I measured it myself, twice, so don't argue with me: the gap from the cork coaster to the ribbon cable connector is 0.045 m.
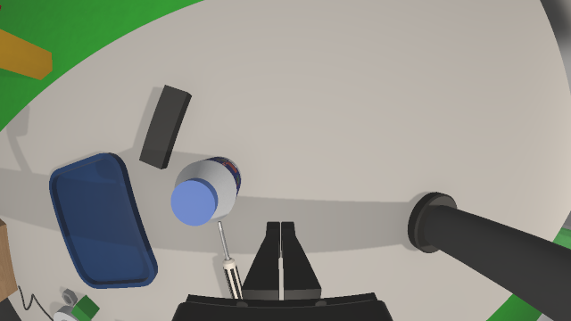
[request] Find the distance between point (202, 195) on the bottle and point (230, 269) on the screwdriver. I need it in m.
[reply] About 0.153 m.
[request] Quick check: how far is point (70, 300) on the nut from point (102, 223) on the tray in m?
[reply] About 0.194 m.
